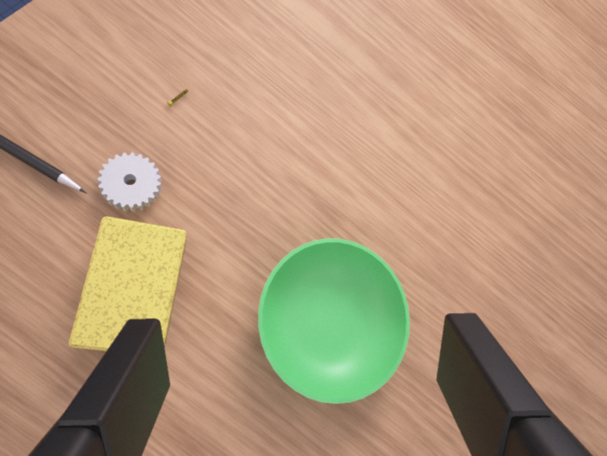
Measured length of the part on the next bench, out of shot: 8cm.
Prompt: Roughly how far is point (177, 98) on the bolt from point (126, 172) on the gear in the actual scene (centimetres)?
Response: I get 7.9cm.

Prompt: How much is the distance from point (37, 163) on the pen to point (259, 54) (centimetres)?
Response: The distance is about 20.3cm.

